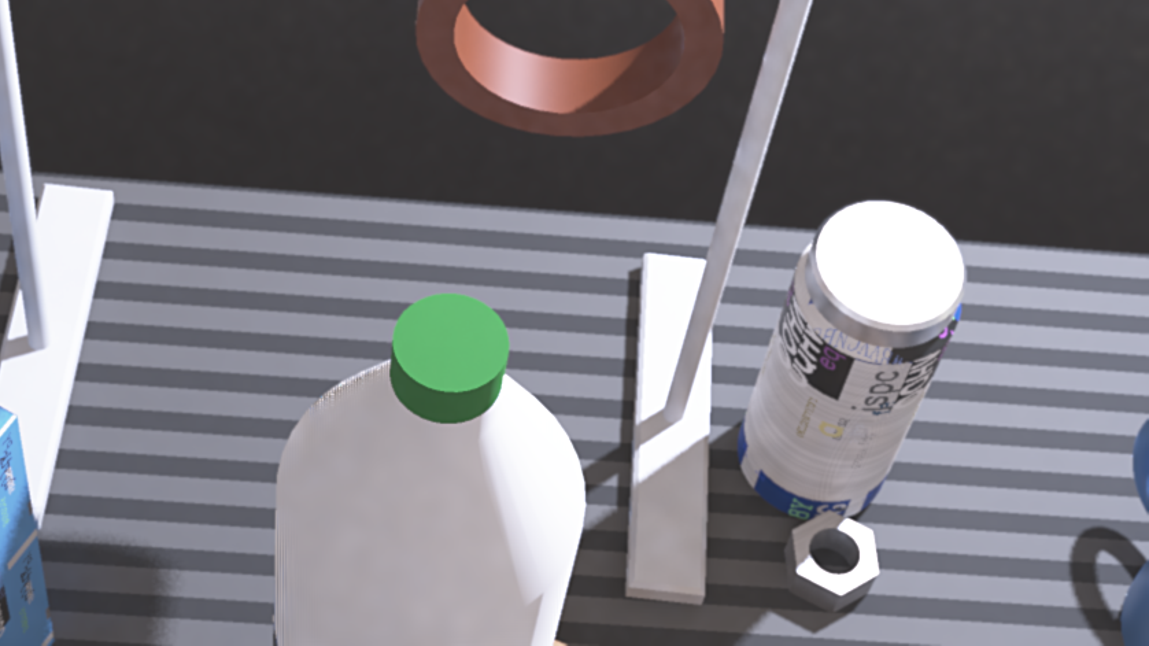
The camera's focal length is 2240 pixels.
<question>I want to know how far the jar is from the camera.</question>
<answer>80.7cm</answer>
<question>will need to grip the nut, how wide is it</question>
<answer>3.6cm</answer>
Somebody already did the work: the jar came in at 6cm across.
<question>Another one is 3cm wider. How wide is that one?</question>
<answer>9cm</answer>
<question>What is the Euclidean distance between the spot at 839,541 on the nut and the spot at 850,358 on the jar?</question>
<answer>11.8cm</answer>
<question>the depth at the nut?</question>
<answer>89.8cm</answer>
